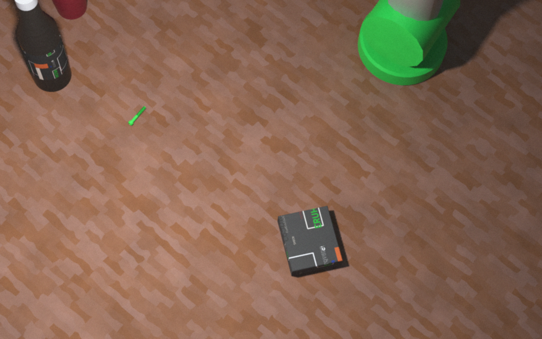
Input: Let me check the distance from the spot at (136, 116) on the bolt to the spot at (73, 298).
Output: 1 ft
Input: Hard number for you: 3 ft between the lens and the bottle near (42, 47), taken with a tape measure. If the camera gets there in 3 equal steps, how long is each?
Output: 1 ft
